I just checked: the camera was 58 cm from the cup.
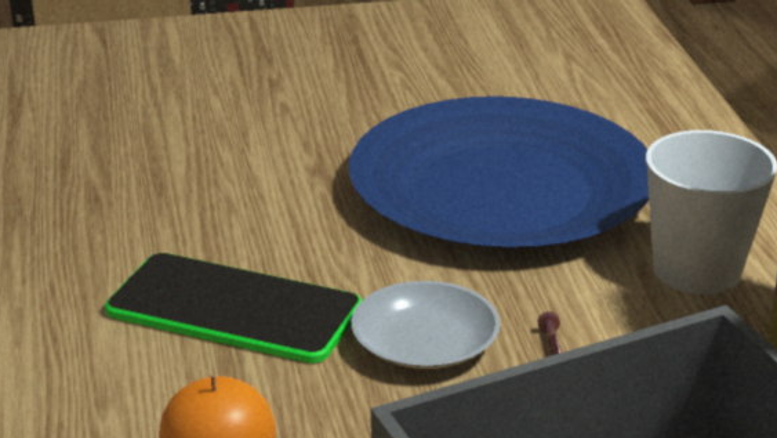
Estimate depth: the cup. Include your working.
Distance from the camera = 58.0 cm (given)
No estimate is needed, so the answer is 58.0 cm.
